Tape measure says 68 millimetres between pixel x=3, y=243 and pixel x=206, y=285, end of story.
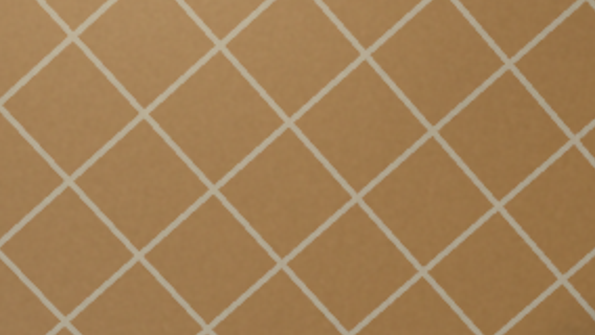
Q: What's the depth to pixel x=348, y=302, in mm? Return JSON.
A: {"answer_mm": 280}
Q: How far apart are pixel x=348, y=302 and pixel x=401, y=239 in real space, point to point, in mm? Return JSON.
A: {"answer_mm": 28}
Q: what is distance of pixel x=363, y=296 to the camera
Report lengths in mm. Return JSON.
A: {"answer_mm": 279}
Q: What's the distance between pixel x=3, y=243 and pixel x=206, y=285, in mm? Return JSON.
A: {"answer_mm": 68}
